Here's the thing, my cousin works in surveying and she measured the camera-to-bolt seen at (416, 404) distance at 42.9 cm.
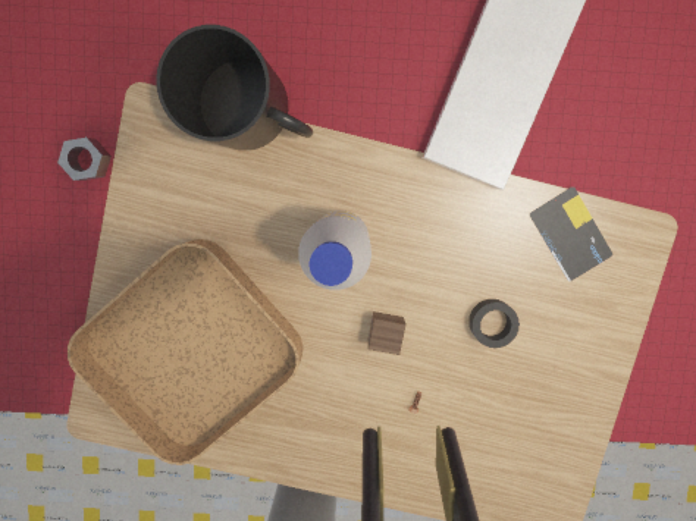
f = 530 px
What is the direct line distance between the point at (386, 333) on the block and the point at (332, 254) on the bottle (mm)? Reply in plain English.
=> It comes to 144 mm.
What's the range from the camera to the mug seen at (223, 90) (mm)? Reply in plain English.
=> Depth: 400 mm.
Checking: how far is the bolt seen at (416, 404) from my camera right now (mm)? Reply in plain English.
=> No need to estimate: it's 429 mm.
